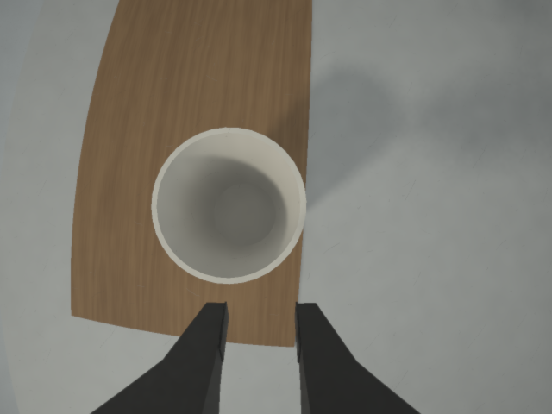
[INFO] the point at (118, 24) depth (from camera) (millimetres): 275
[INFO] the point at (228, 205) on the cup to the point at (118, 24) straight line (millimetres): 230
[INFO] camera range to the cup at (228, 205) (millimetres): 258
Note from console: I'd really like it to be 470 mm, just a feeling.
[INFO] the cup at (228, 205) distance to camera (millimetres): 258
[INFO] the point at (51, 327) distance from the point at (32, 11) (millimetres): 1905
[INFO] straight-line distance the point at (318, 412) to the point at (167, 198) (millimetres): 137
